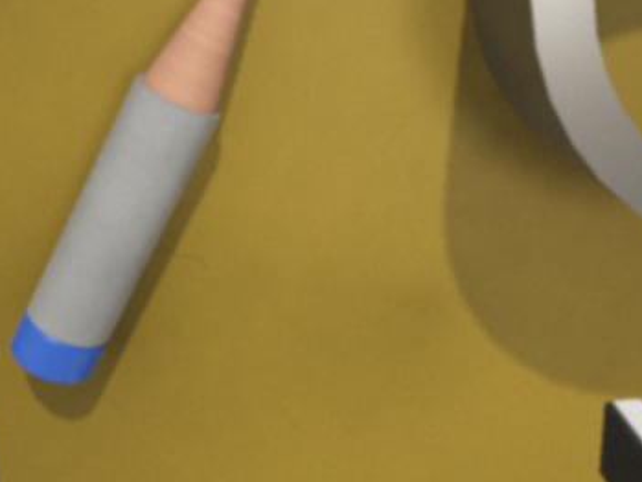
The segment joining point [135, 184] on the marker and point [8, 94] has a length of 3.8 centimeters.
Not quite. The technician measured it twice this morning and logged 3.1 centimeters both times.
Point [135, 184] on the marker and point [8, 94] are 3.1 centimeters apart.
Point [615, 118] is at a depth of 10.8 centimeters.
